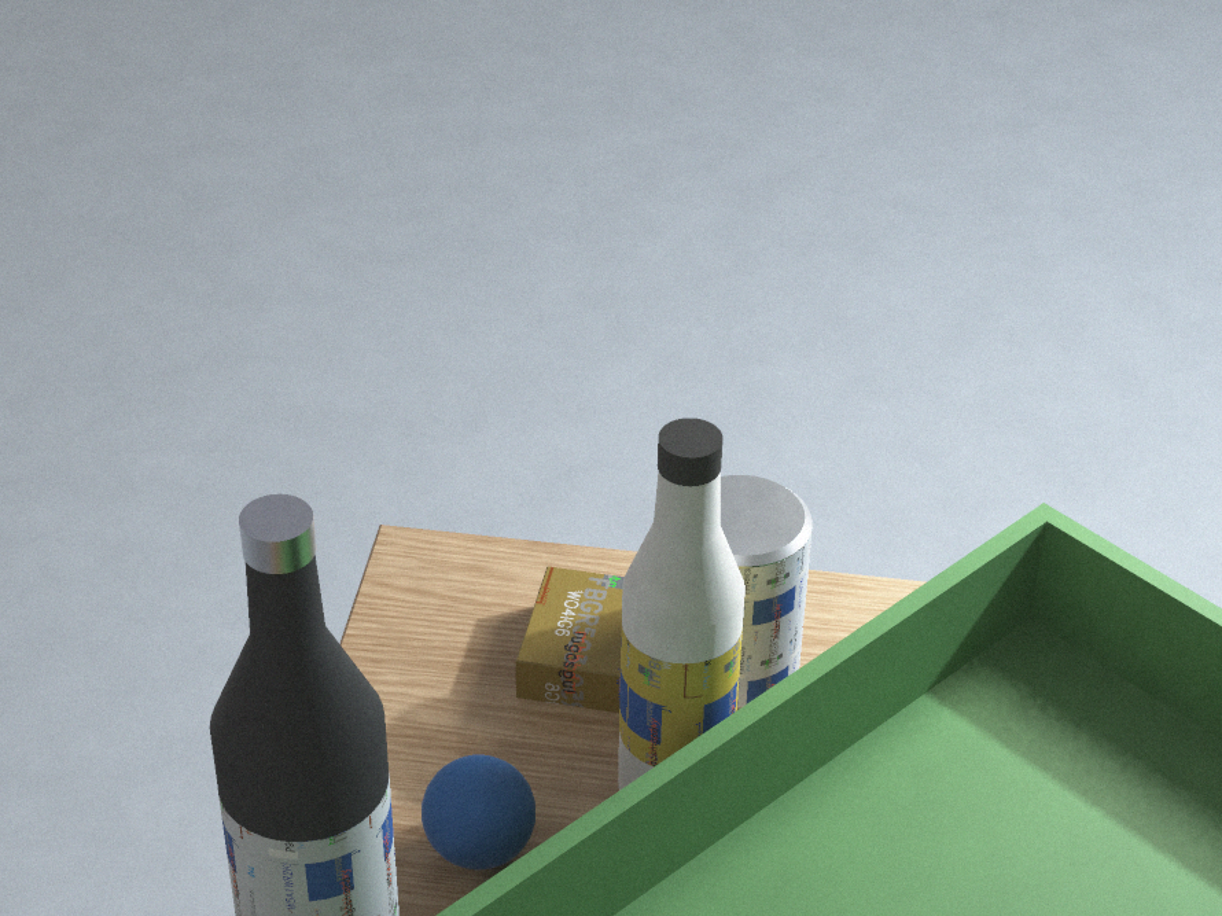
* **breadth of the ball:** 2.2 inches
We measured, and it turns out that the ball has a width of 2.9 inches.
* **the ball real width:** 2.9 inches
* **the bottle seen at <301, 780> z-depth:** 52.3 inches
